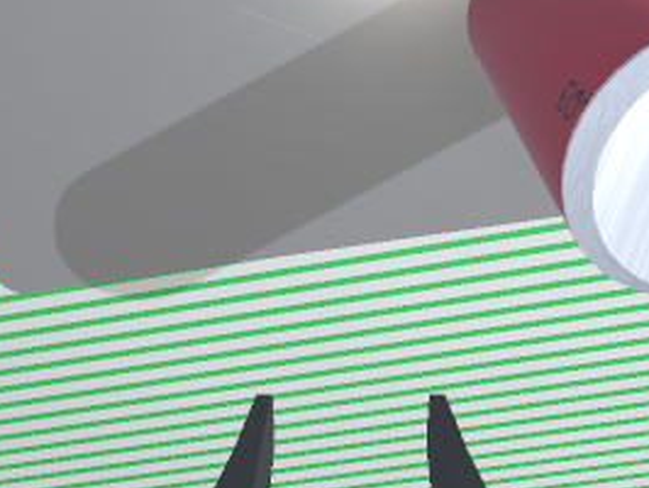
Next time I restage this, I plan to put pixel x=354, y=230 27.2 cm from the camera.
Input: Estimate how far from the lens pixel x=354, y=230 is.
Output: That's 27.7 cm.
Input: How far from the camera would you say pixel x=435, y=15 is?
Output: Its depth is about 23.4 cm.
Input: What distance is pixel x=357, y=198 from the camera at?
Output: Roughly 27 cm from the viewpoint.
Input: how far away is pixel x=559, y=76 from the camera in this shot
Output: Around 13.1 cm.
